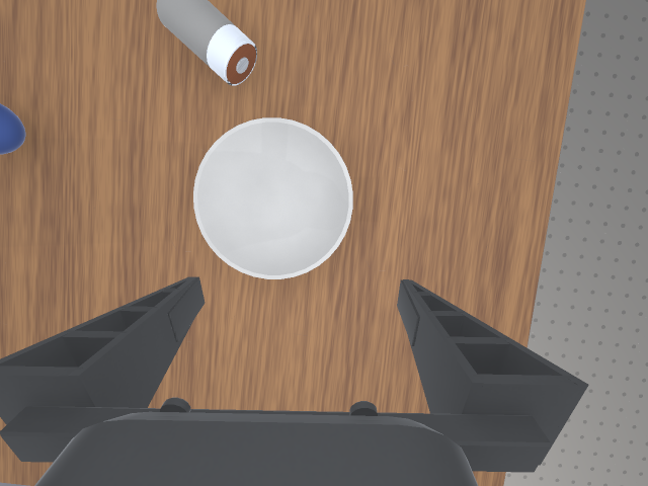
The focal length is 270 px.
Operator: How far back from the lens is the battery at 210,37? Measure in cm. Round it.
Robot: 18 centimetres
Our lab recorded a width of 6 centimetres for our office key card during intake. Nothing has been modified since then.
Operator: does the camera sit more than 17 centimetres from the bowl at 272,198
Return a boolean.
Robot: True
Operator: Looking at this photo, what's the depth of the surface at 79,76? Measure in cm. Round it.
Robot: 21 centimetres
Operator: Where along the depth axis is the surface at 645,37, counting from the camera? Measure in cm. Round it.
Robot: 84 centimetres
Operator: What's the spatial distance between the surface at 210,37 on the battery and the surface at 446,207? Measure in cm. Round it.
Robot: 21 centimetres
